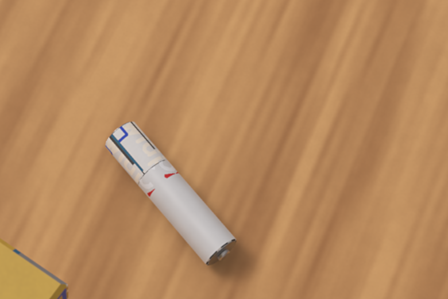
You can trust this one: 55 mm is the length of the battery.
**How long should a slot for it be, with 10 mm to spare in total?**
That comes to 65 mm.

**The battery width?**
12 mm

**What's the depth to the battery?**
The depth is 495 mm.

